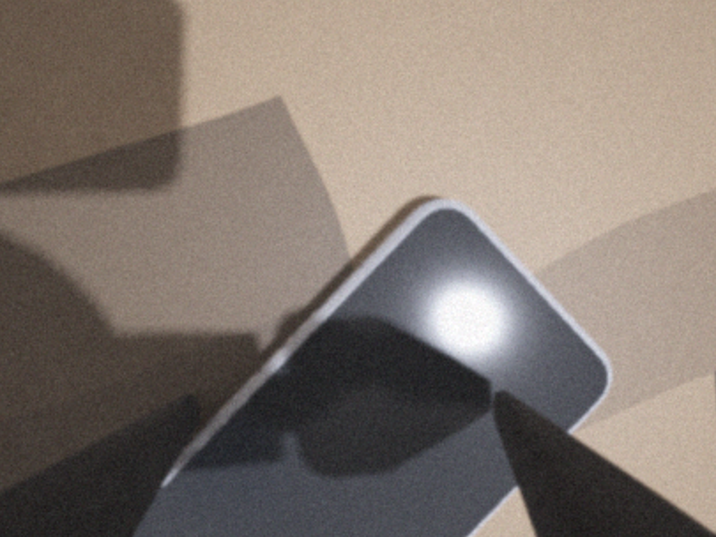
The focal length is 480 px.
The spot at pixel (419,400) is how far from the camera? 11.4 cm
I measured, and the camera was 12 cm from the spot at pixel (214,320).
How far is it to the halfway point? 6 cm
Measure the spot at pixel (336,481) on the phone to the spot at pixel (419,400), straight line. 2.9 cm
